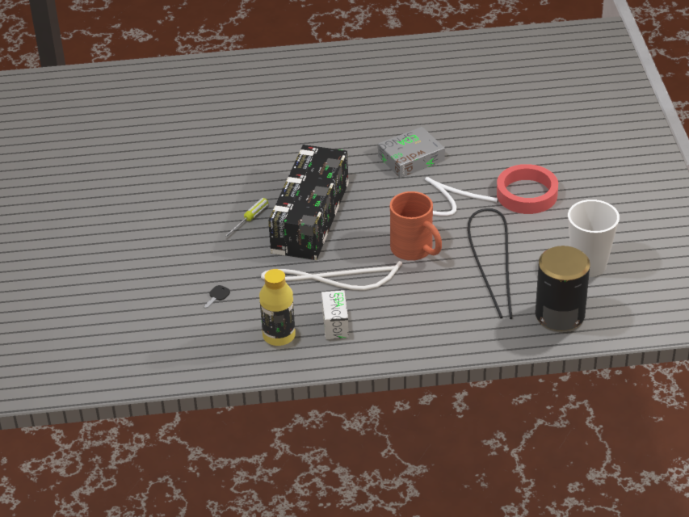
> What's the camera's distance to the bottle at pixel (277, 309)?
about 2.38 metres
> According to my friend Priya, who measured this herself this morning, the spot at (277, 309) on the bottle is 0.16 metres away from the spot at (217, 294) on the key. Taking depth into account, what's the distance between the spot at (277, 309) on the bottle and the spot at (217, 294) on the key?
0.16 metres
